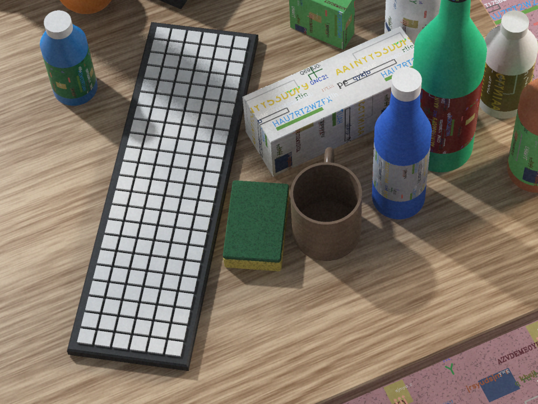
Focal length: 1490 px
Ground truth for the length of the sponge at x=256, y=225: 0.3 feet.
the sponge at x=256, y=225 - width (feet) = 0.2
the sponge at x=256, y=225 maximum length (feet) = 0.3
